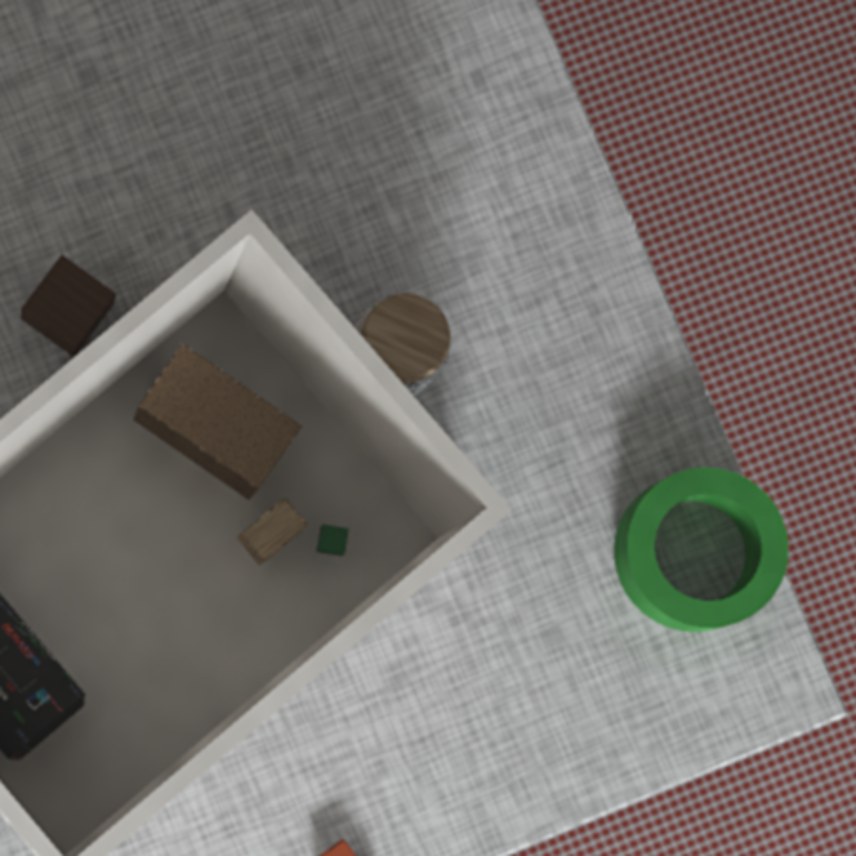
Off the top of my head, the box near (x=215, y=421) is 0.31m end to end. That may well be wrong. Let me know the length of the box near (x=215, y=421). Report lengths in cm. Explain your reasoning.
Distance from the camera ≈ 215.0 cm
Opposite edges: (156, 380), (276, 463)
Size in pixels = √((276 - 156)² + (463 - 380)²) = 146 px
Focal length ≈ 3070 px
True size = distance from the camera · size in pixels / focal length = 215.0 · 146 / 3070 = 10.2 cm
